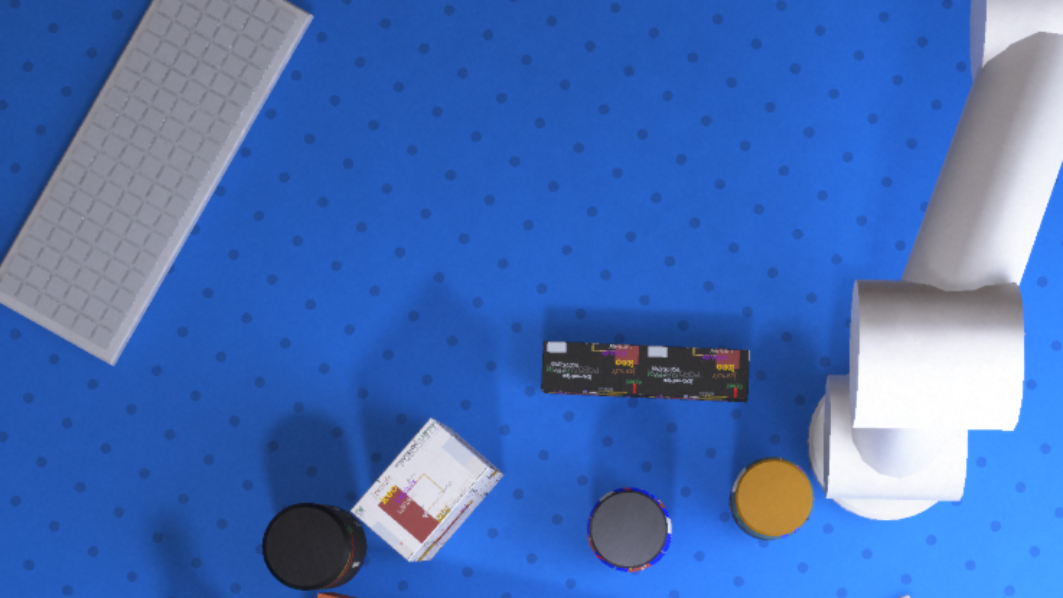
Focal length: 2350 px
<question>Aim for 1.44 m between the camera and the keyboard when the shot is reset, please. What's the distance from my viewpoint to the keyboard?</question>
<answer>2.07 m</answer>
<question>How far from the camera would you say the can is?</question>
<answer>1.97 m</answer>
